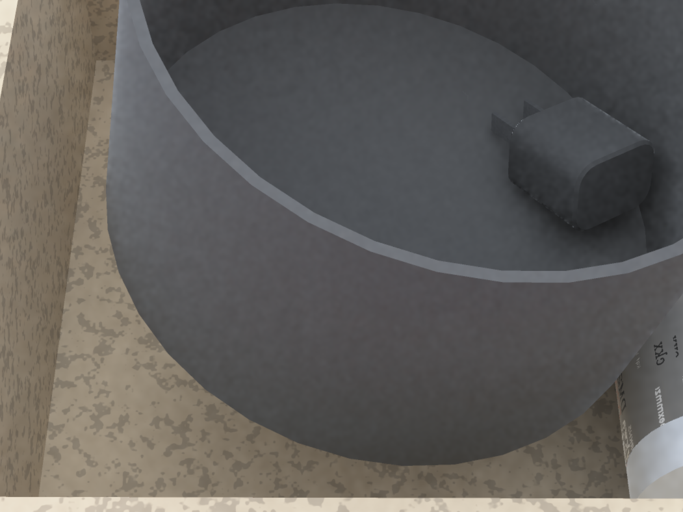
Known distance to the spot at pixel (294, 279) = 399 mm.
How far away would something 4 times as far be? 1596 mm.
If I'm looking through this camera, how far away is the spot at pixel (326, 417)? Approx. 450 mm.
